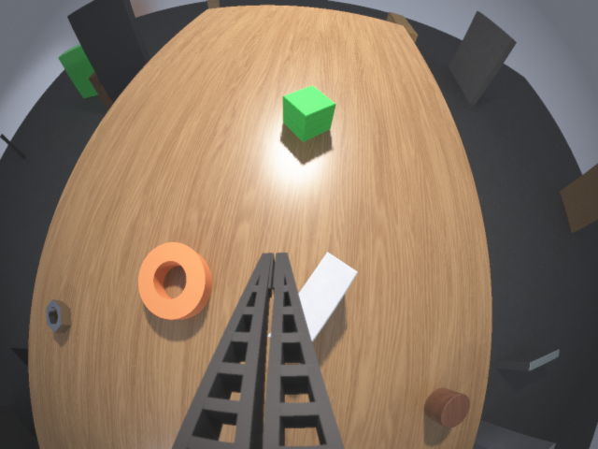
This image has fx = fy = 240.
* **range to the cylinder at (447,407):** 127 mm
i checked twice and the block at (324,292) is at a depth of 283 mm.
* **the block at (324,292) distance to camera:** 283 mm
